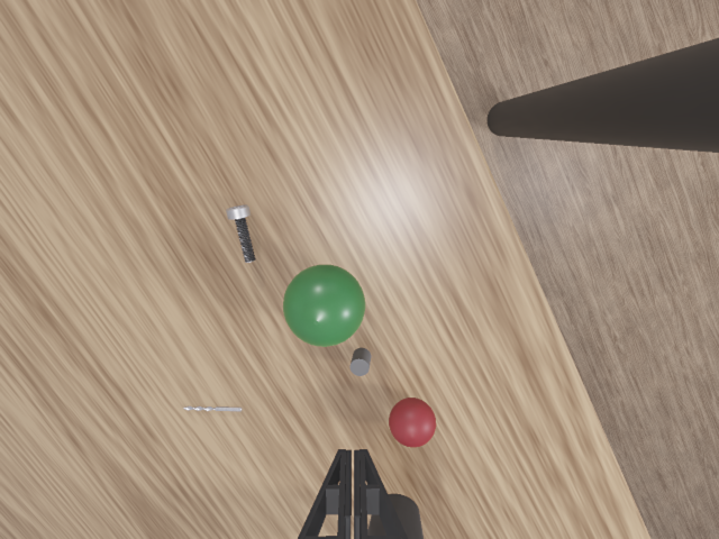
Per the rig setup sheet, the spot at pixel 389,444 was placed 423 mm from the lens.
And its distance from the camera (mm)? 423
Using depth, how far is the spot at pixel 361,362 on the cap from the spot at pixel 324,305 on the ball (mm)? 86
